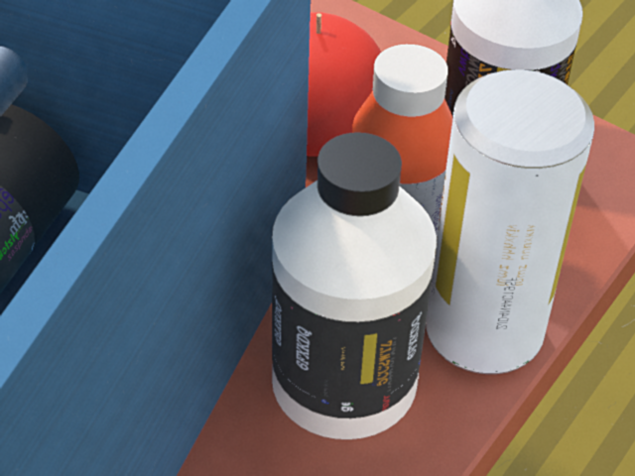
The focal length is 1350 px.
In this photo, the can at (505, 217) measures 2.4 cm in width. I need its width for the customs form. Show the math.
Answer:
True size = 2.4 cm (your figure)
Answer: 2.4 cm
